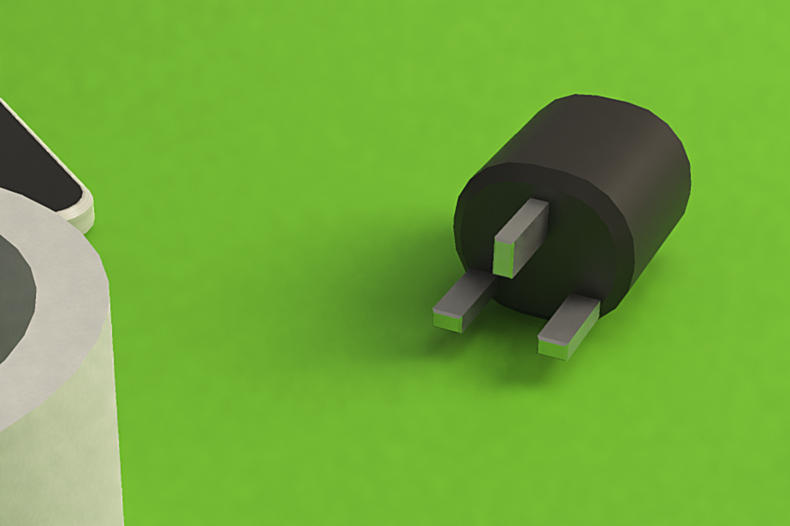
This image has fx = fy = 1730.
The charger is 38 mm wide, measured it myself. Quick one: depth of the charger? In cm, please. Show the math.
Real size = 3.8 cm (from the question)
Edges: (476, 172), (633, 284)
Apparent size = √((633 − 476)² + (284 − 172)²) = 193 px
Distance = focal length × real size ÷ apparent size = 1730 × 3.8 ÷ 193 = 34.1 cm
